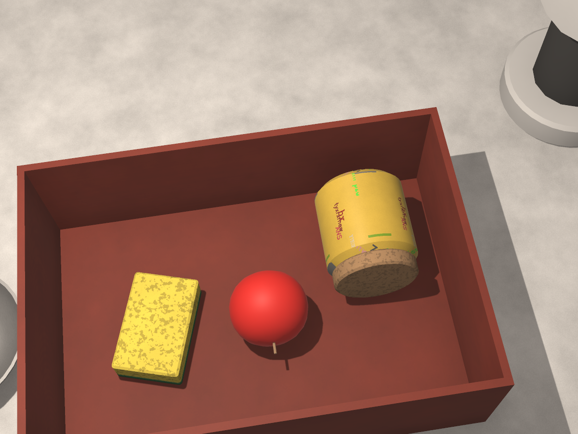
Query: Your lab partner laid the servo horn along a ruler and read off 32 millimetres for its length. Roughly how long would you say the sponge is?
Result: 97 millimetres
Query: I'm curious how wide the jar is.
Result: 83 millimetres
